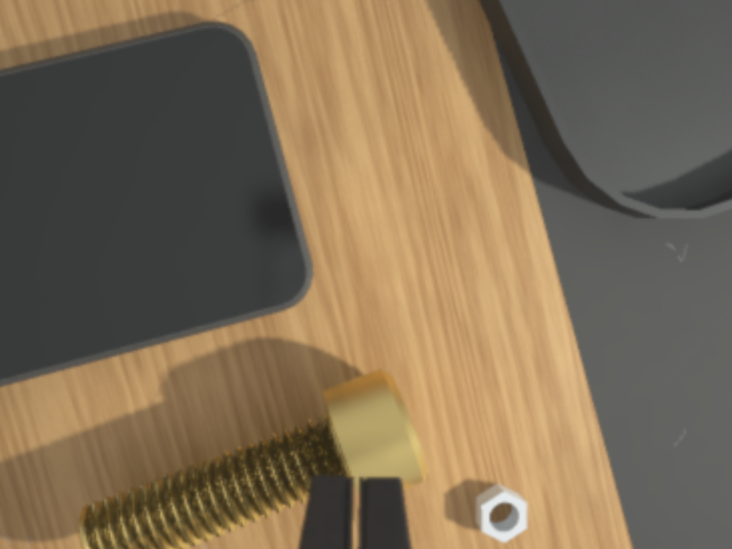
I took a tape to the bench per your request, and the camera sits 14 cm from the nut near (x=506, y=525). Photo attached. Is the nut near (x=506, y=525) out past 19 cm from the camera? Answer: Nope
